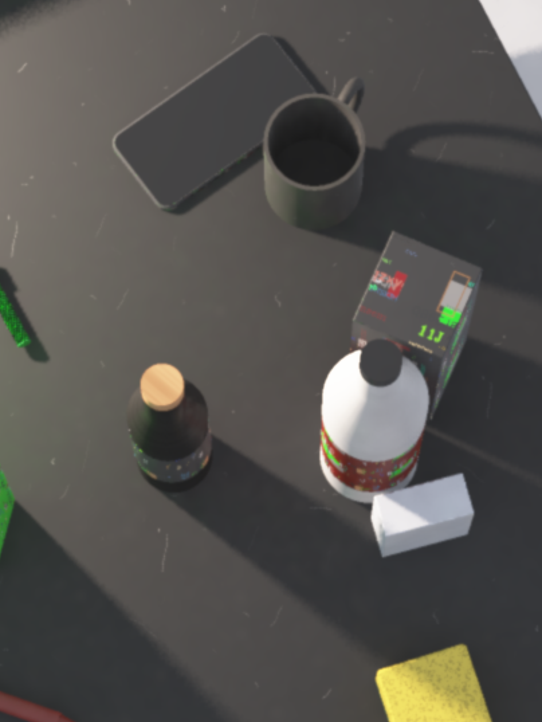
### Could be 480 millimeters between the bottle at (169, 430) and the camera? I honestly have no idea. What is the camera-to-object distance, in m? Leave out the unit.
2.13

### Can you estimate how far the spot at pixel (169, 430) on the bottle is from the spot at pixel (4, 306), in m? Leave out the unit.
0.25

